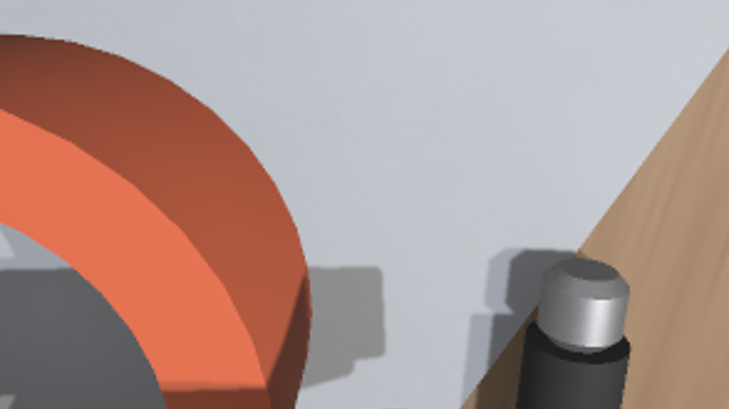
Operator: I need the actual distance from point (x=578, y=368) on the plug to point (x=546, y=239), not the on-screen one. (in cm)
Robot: 2.6 cm
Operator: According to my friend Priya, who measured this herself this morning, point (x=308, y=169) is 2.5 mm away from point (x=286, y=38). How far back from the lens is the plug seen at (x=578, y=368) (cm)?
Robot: 15.3 cm
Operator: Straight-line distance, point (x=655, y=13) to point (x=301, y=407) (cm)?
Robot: 10.4 cm
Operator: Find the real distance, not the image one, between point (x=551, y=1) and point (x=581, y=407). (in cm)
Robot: 7.3 cm
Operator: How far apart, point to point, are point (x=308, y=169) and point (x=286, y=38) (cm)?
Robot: It looks closer to 2.5 cm, so I'd double-check that 2.5 mm.
